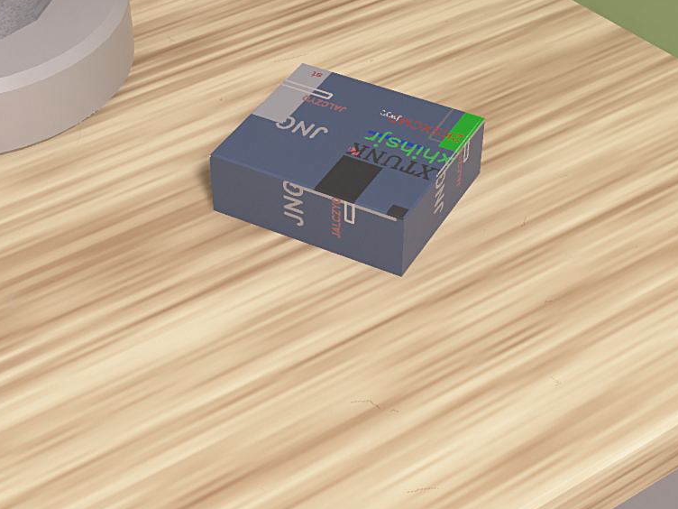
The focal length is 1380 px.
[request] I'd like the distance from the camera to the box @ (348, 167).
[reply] Approximately 0.497 m
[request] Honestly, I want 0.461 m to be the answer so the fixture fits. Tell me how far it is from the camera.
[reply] Approximately 0.497 m
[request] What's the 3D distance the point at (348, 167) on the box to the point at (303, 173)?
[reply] Approximately 0.017 m
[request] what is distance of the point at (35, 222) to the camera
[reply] Approximately 0.516 m
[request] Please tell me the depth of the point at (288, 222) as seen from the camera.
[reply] Approximately 0.504 m
